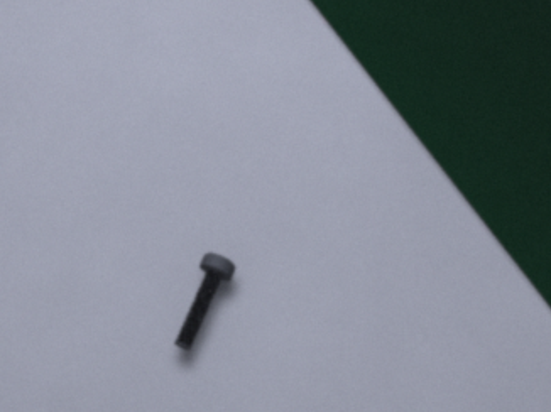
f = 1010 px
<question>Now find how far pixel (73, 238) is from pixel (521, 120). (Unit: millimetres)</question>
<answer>358 mm</answer>
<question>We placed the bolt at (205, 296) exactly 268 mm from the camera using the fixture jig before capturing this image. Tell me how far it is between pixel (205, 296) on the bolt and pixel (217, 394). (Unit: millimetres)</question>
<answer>26 mm</answer>
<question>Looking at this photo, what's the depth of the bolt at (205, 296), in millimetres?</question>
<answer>268 mm</answer>
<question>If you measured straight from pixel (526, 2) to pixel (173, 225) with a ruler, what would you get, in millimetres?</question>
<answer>296 mm</answer>
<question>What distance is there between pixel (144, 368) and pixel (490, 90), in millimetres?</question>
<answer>372 mm</answer>
